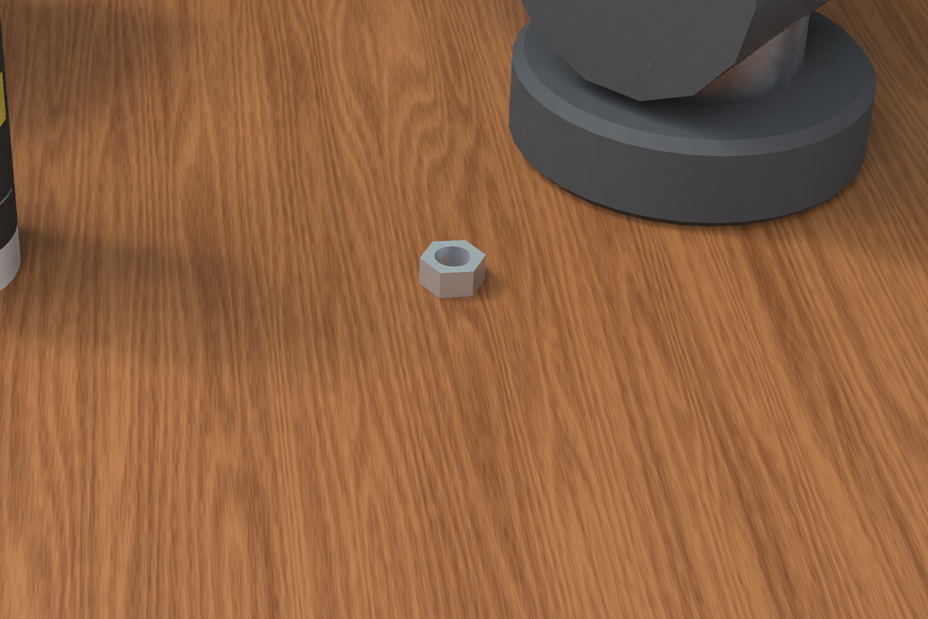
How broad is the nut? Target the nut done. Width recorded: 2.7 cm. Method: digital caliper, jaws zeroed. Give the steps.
Real size = 2.7 cm (given)
So the width is 2.7 cm.
